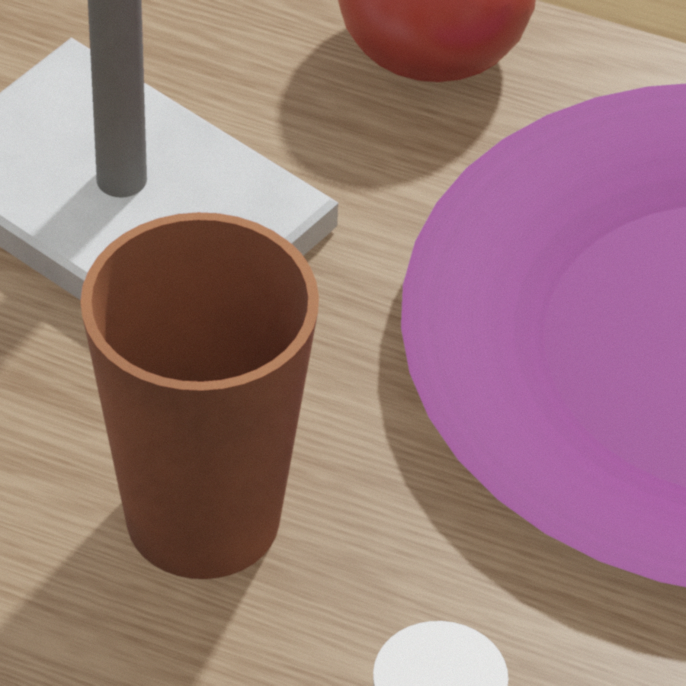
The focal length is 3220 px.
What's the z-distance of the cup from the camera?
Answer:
About 89.5 cm
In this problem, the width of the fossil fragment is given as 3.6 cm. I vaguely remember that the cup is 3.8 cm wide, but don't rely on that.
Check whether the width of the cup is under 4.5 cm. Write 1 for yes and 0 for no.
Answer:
0
